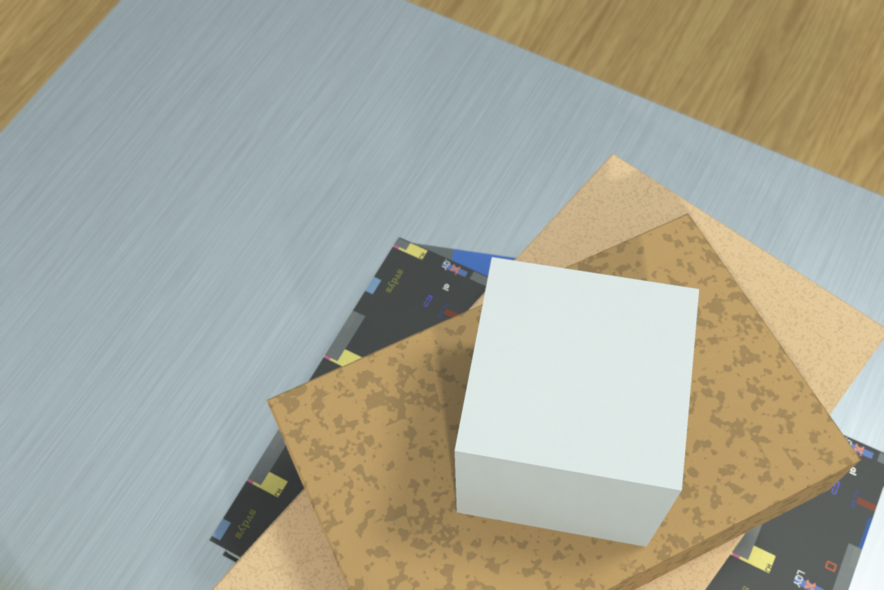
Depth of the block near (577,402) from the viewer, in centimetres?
Seen from the camera, the block near (577,402) lies at a depth of 24.5 cm.
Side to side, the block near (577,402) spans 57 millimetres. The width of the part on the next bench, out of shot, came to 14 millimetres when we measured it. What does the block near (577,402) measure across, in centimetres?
In reality, the block near (577,402) is 5.7 cm wide.
